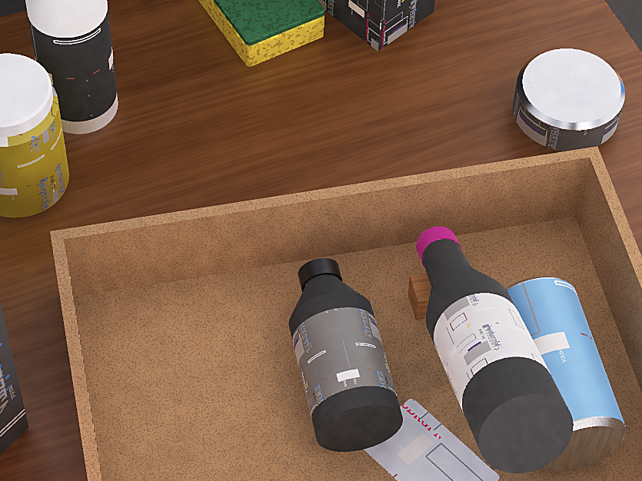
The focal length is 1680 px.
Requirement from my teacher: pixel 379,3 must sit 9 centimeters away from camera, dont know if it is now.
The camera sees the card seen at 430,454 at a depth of 116 centimeters.
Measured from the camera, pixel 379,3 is 134 centimeters away.
